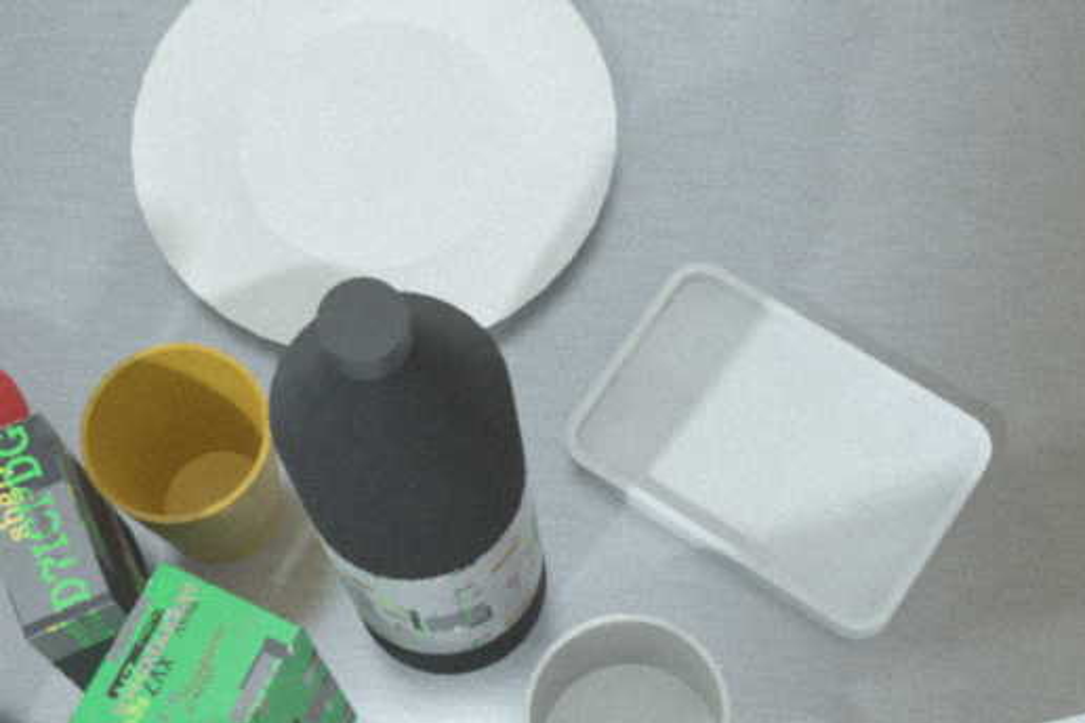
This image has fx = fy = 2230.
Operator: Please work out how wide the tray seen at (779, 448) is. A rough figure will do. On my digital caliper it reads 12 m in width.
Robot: That 12 m doesn't fit this picture. I'd estimate 12 centimeters.
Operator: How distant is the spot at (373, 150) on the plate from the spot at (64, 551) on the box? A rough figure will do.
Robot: approx. 31 centimeters
